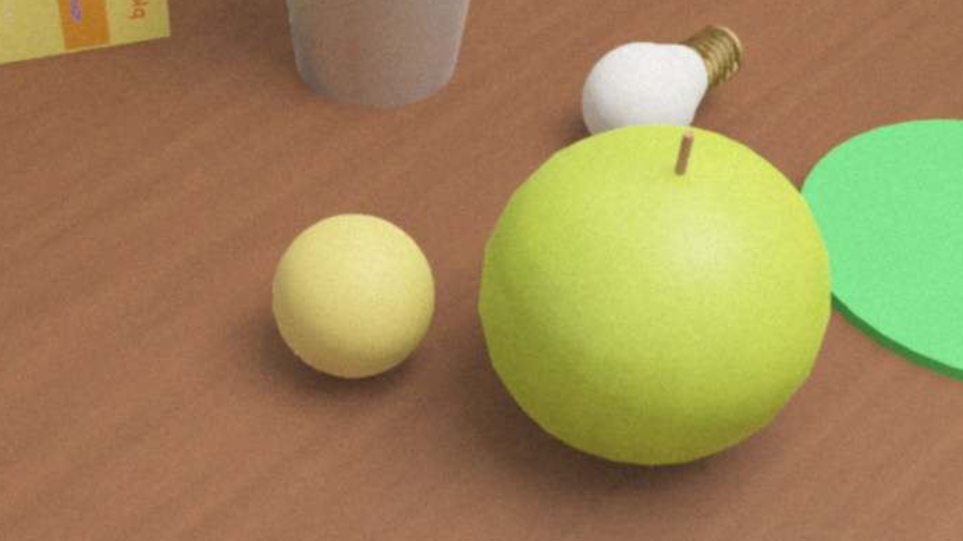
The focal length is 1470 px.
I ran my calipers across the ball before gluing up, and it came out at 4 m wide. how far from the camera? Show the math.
4 m can't be right, so I'll go by the picture.
Real span: about 3.8 cm
Endpoints: (273, 295), (433, 295)
Span in the image = 433 - 273 = 160 px
Depth = focal length * real span / span in the image = 1470 * 3.8 / 160 = 34.9 cm
